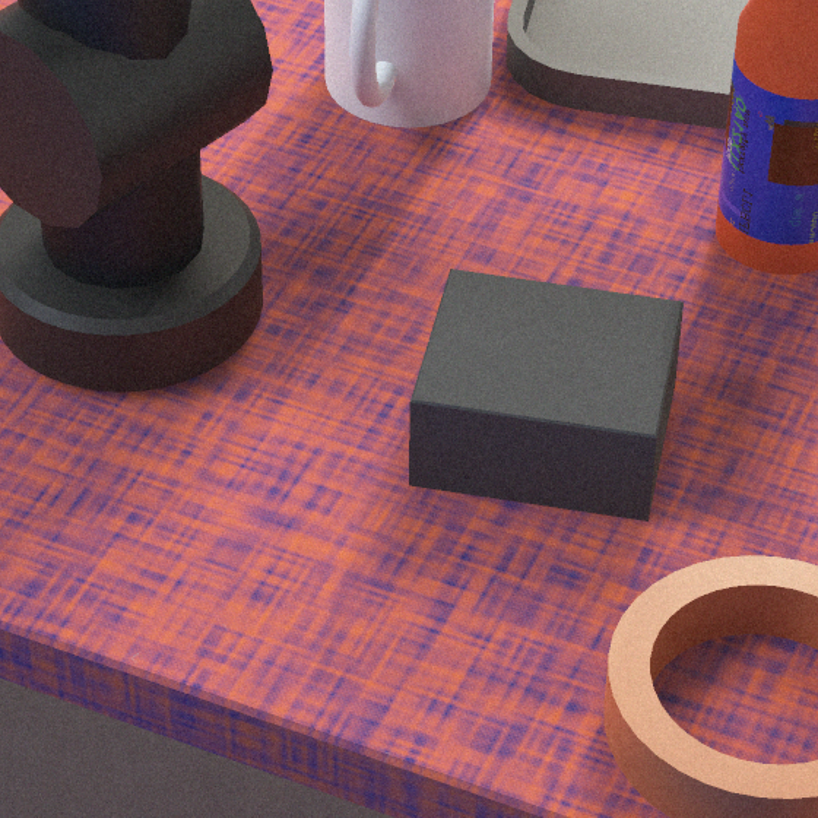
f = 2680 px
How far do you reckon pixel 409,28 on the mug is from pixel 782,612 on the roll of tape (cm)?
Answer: ~30.8 centimeters
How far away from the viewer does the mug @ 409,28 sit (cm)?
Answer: Looks like 106.7 centimeters.
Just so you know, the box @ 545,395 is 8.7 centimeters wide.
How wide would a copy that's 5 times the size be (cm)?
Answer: It works out to 43.5 centimeters.
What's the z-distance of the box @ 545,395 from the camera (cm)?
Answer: That's 92 centimeters.
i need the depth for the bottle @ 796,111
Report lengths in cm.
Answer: That's 98.4 centimeters.
